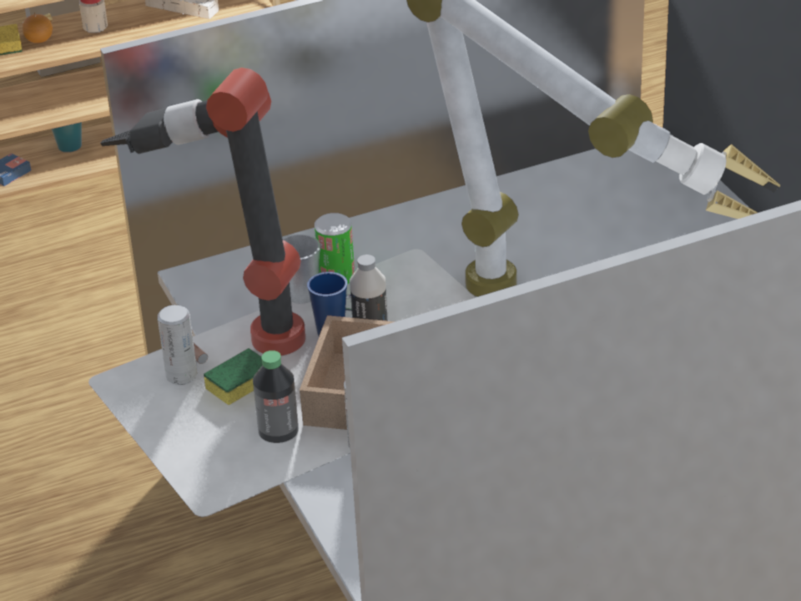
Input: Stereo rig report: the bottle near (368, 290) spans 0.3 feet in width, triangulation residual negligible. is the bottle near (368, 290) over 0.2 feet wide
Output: Yes
